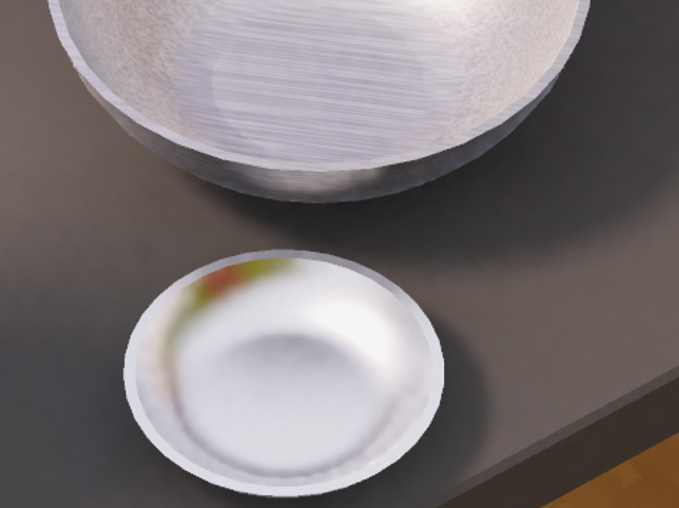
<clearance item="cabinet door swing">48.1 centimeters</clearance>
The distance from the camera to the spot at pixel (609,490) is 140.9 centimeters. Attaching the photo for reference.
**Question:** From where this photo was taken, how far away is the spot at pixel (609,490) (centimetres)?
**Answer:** It's 140.9 centimeters away.

